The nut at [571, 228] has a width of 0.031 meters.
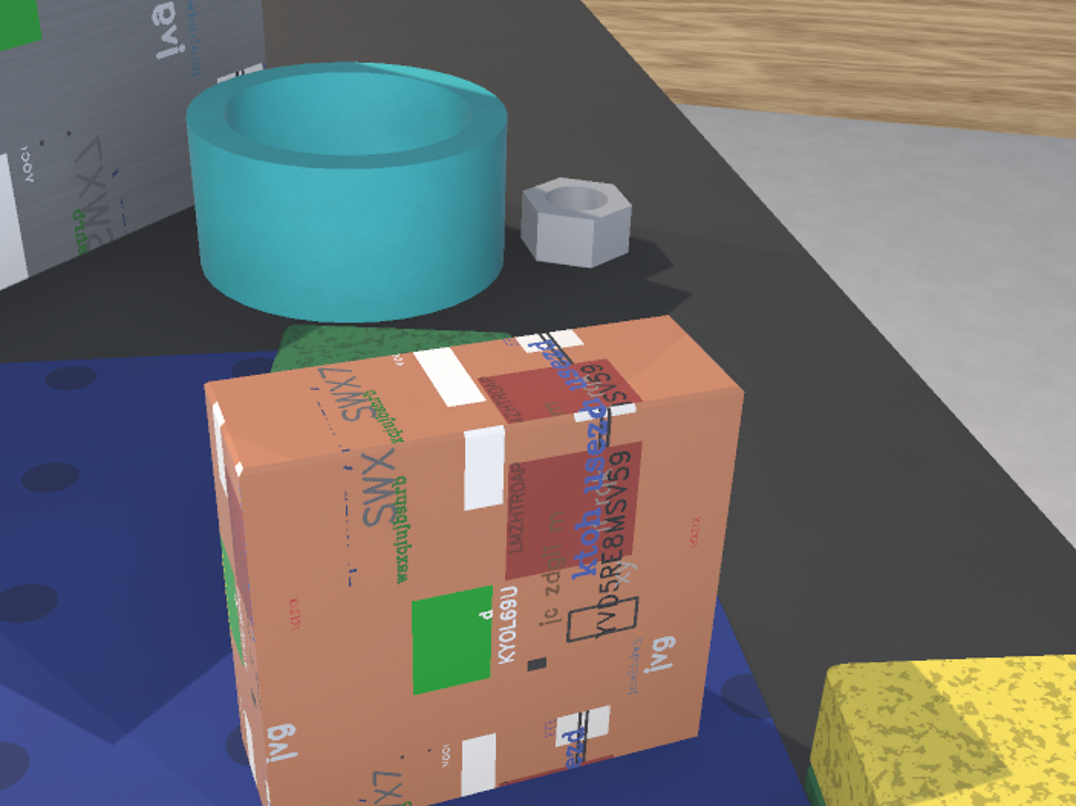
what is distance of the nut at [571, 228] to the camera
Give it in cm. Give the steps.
Physical size = 3.1 cm (from the question)
Endpoints: (522, 218), (630, 227)
Apparent size = sqrt((630 - 522)^2 + (227 - 218)^2) = 108 px
Focal length ≈ 1410 px
Distance from the camera = focal length * physical size / apparent size = 1410 * 3.1 / 108 = 40.5 cm
